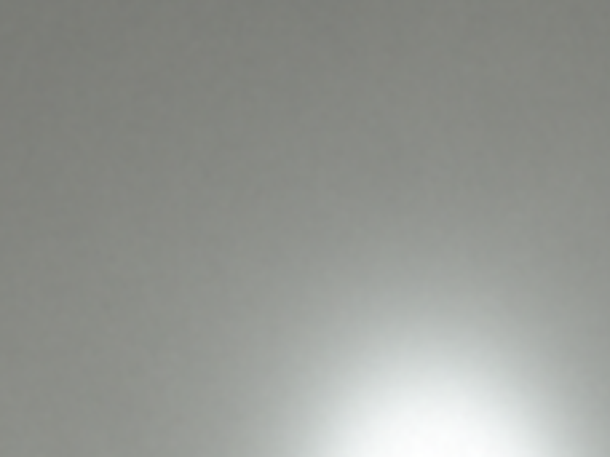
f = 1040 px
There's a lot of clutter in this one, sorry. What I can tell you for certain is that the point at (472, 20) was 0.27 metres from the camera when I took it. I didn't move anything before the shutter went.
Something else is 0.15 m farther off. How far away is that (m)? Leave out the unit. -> 0.42
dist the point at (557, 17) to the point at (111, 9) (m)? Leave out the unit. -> 0.116
